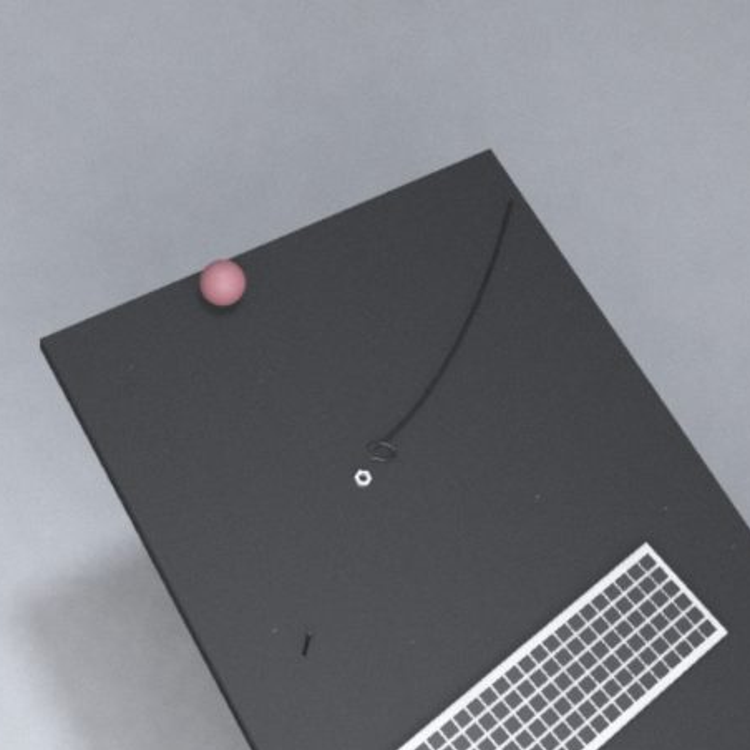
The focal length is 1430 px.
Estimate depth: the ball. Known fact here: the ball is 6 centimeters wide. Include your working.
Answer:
Real size = 6.0 cm (your figure)
Endpoints: (199, 282), (244, 282)
Size in pixels = 244 - 199 = 45 px
Distance from the camera = focal length × real size / size in pixels = 1430 × 6.0 / 45 = 190.7 cm
